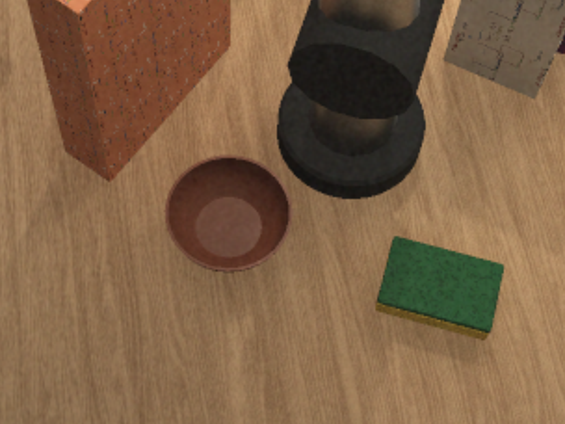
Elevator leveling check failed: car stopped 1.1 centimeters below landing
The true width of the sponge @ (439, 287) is 6.9 centimeters.
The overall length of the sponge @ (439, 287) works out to 9.9 centimeters.
